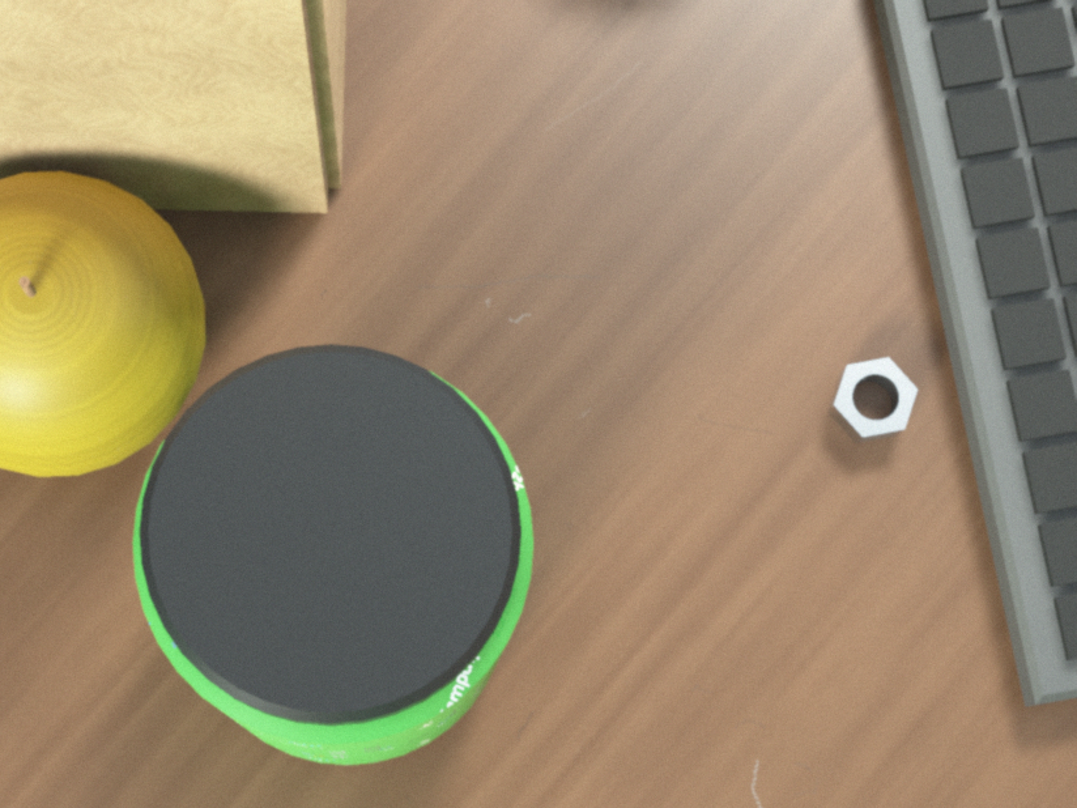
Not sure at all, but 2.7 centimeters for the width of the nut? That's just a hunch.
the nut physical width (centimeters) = 2.1
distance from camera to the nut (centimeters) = 61.3
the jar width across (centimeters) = 8
